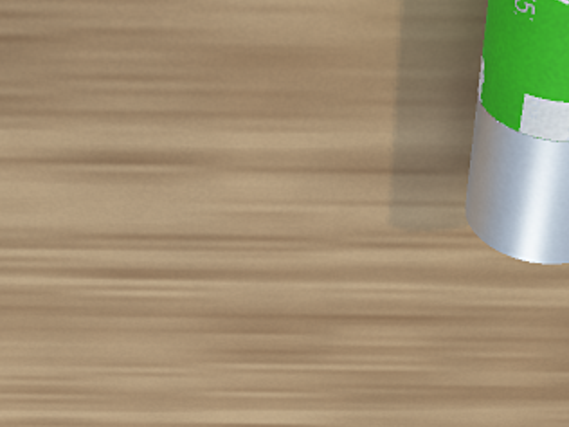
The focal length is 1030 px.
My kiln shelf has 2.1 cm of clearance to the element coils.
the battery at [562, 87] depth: 15 cm
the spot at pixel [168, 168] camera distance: 19 cm
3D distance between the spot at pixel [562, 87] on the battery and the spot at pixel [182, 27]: 6 cm
